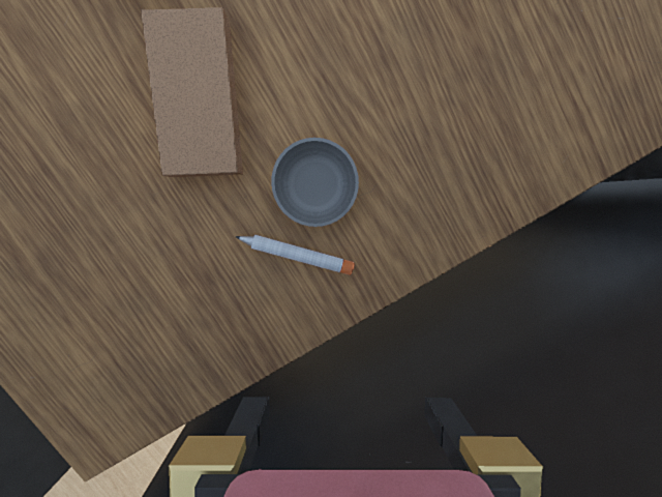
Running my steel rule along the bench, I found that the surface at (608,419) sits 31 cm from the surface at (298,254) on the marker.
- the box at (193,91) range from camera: 32.5 cm
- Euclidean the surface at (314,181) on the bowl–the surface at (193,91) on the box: 16 cm
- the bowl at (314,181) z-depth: 36.4 cm
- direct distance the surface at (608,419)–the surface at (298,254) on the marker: 31 cm
